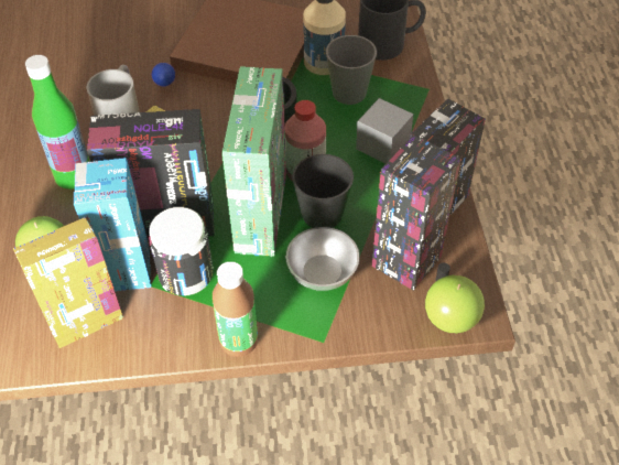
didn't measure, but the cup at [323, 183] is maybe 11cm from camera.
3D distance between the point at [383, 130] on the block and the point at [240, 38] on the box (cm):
35
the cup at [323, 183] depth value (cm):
129
